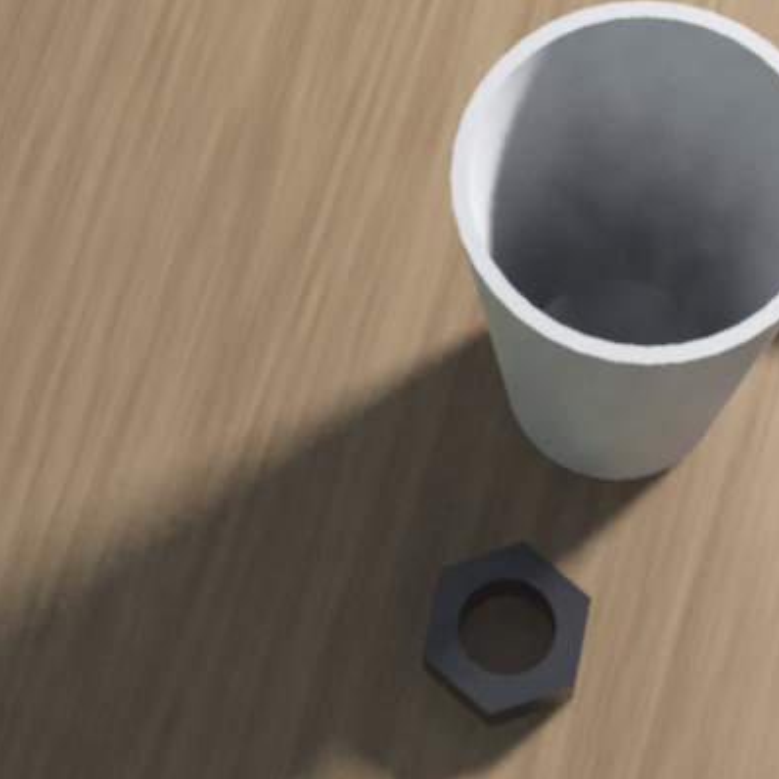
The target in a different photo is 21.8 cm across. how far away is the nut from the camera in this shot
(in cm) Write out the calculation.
Physical size ≈ 3.2 cm
Endpoints: (430, 619), (582, 648)
Apparent size = √((582 − 430)² + (648 − 619)²) = 155 px
Focal length ≈ 2360 px
Distance = focal length × physical size ÷ apparent size = 2360 × 3.2 ÷ 155 = 48.7 cm
